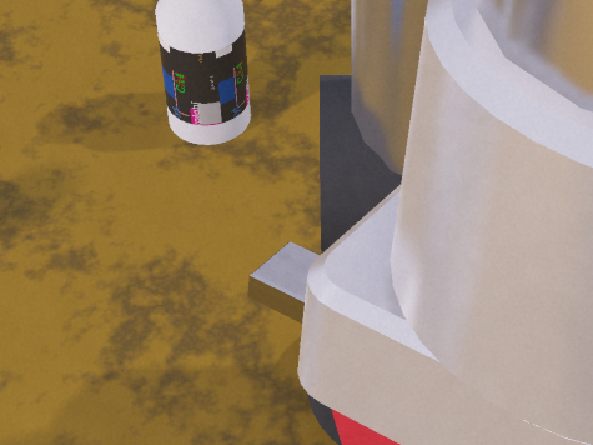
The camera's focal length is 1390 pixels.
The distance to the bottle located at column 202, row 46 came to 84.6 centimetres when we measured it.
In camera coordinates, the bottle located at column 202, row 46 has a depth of 84.6 centimetres.
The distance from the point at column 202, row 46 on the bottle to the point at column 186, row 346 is 18.5 centimetres.
